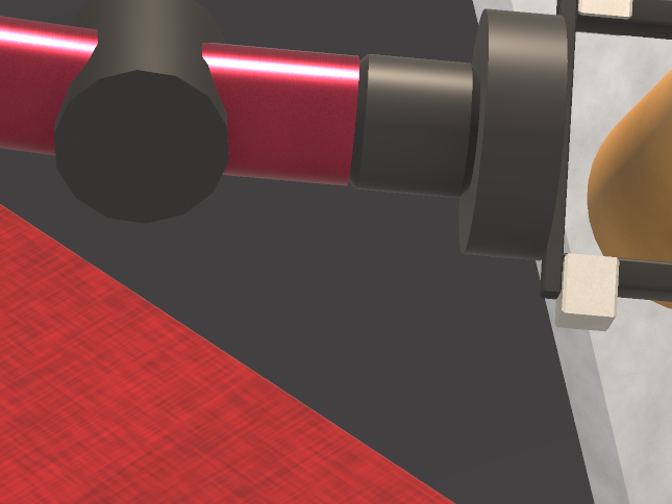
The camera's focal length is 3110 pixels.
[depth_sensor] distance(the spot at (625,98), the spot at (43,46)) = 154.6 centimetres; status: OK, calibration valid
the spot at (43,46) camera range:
107.7 centimetres
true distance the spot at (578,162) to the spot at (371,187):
149.1 centimetres
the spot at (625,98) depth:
258.4 centimetres
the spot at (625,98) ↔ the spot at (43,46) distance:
154.6 centimetres
